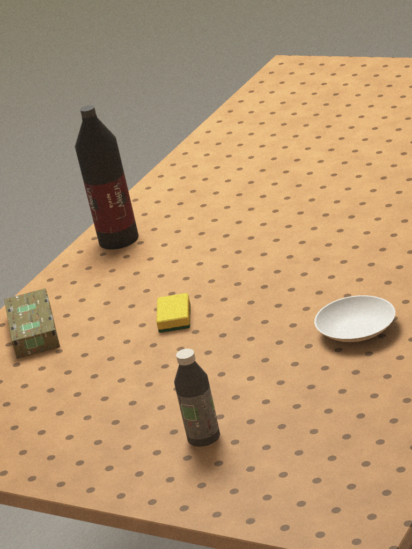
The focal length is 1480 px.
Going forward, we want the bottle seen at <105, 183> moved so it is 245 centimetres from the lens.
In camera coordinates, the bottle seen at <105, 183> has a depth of 309 centimetres.
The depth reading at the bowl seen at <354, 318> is 274 centimetres.
